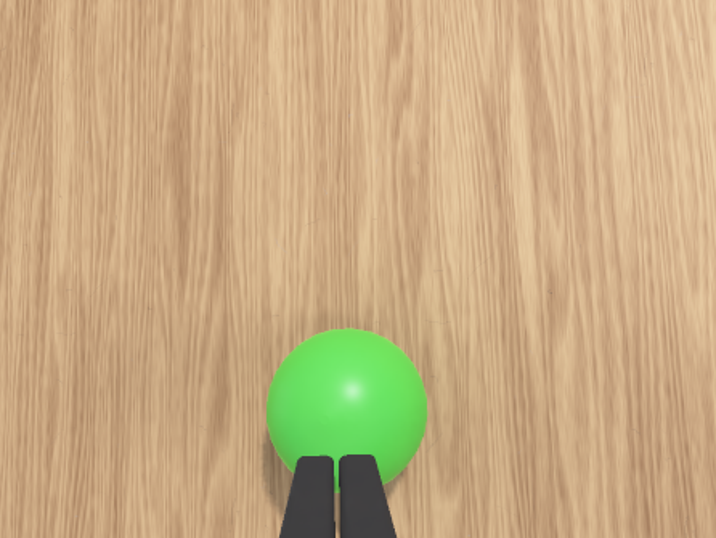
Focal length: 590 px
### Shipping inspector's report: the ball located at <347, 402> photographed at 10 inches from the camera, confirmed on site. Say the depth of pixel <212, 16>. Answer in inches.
15

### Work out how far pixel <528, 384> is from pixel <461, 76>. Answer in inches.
6.9

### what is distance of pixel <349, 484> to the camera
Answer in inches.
5.4

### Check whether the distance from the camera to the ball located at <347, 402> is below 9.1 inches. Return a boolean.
false

